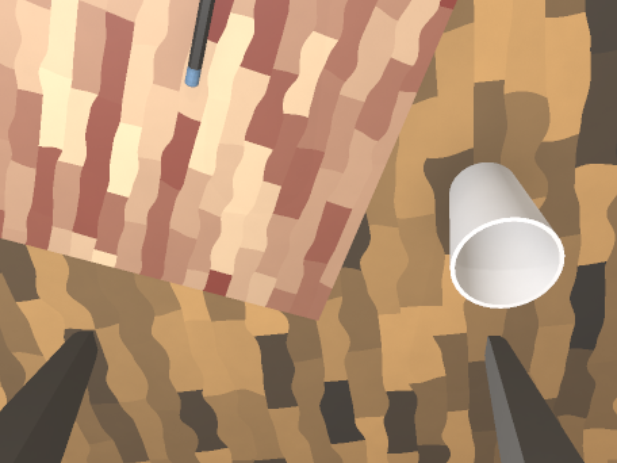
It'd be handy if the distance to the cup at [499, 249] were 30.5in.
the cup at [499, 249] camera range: 19.7in.
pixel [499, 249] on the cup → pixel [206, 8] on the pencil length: 10in.
